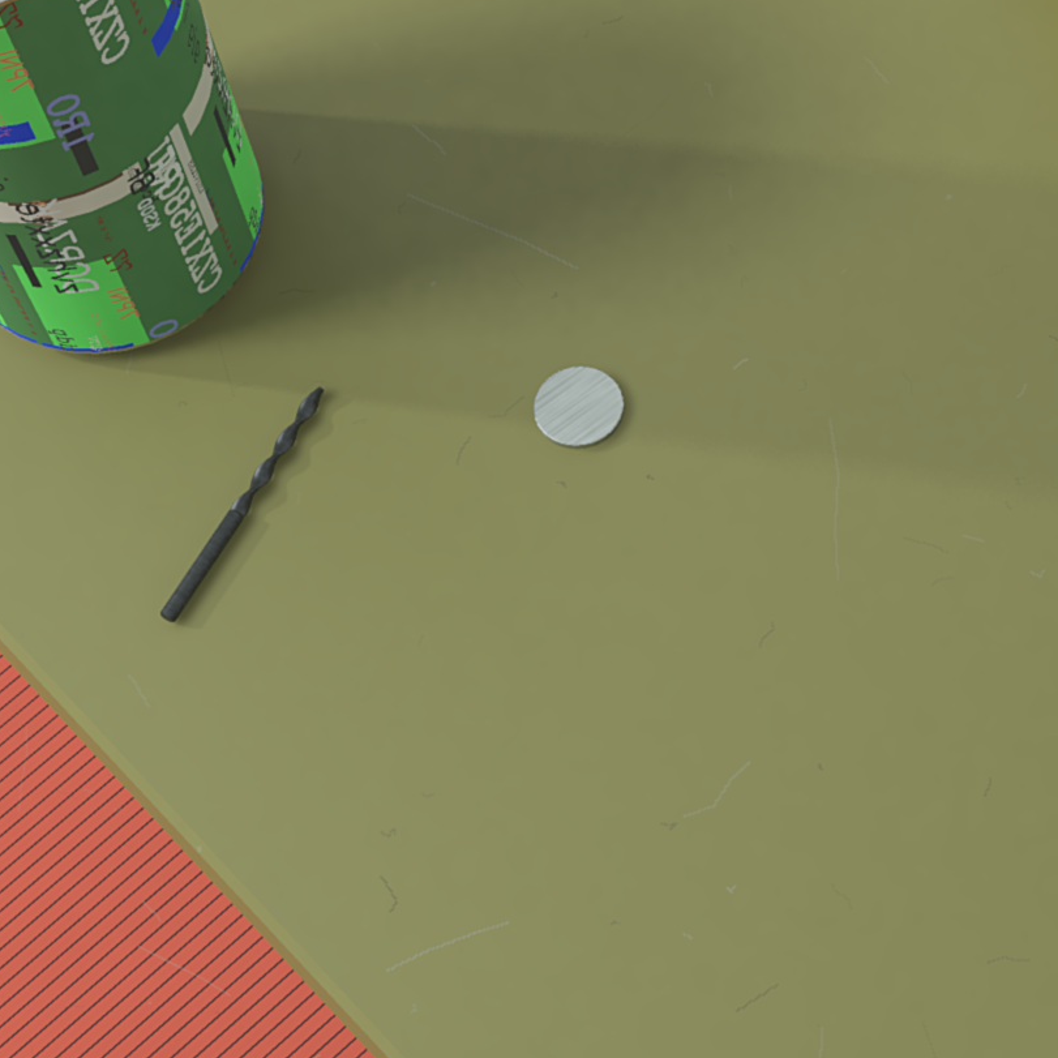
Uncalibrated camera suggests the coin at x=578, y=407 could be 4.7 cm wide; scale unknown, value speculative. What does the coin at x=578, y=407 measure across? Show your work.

Distance ~ 57.0 cm
Endpoints: (534, 407), (622, 407)
Apparent size = 622 - 534 = 88 px
Focal length ~ 2820 px
Real size = distance * apparent size / focal length = 57.0 * 88 / 2820 = 1.8 cm
